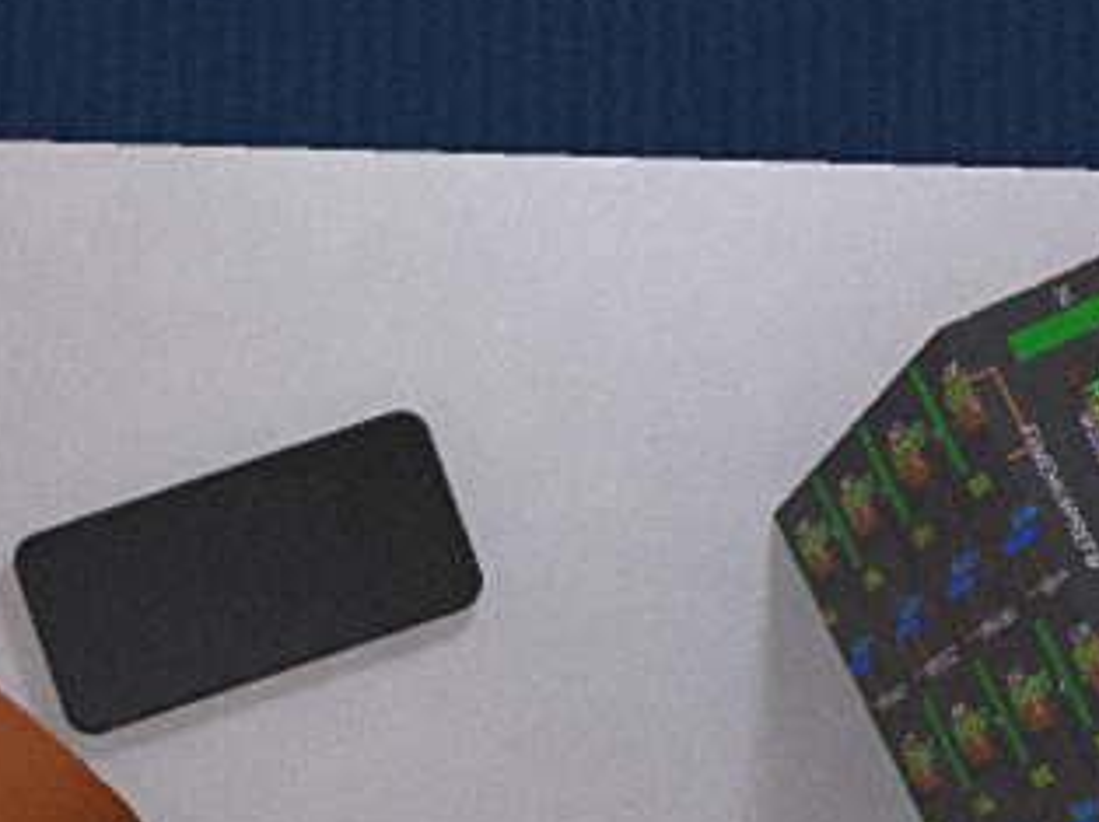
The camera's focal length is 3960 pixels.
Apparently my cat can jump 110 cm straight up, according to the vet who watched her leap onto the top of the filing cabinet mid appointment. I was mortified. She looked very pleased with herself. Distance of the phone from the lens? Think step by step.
Physical size ≈ 7.5 cm
Edges: (215, 474), (281, 670)
Apparent size = √((281 - 215)² + (670 - 474)²) = 207 px
Depth = focal length × physical size / apparent size = 3960 × 7.5 / 207 = 143.5 cm
